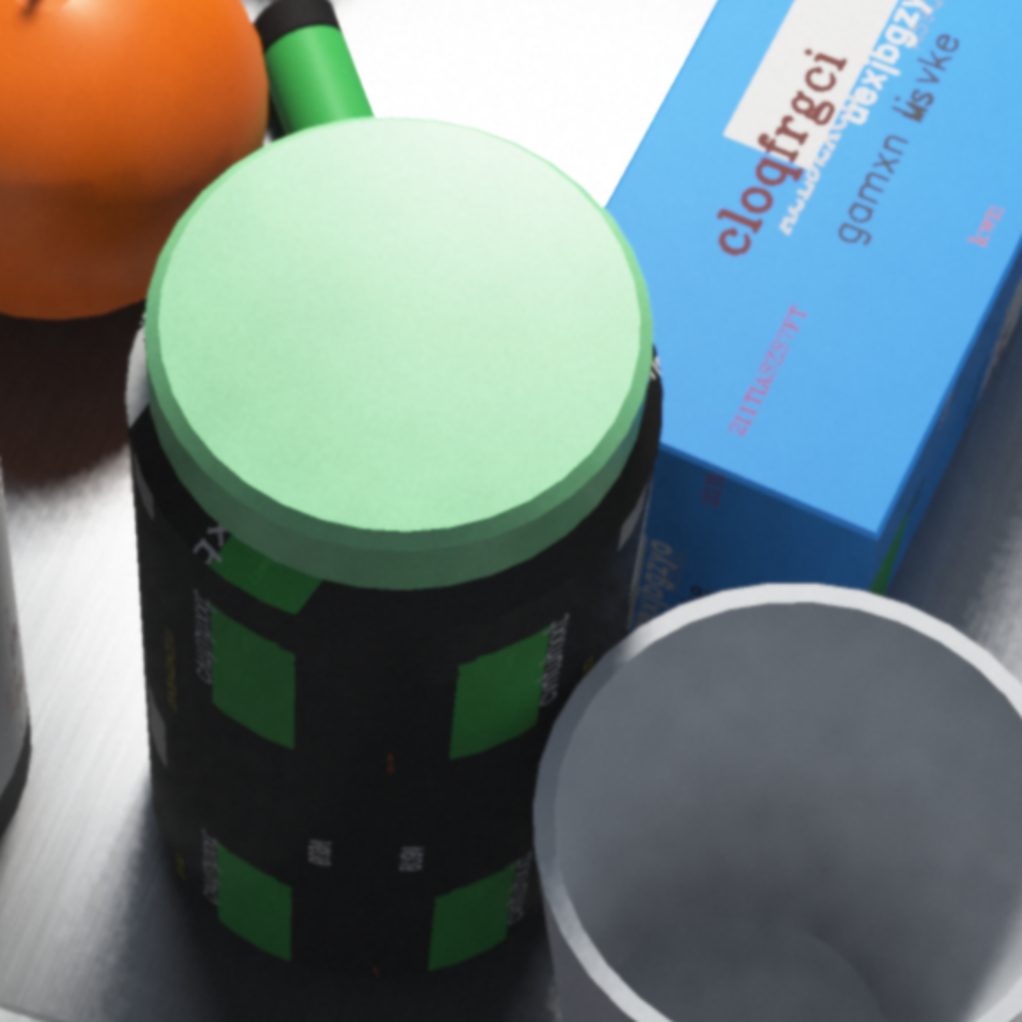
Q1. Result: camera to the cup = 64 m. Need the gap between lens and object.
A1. I think there's been a mix-up: it looks like 64cm, not 64 m.

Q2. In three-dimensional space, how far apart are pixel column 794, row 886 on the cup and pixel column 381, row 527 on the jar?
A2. The distance is about 15.4cm.

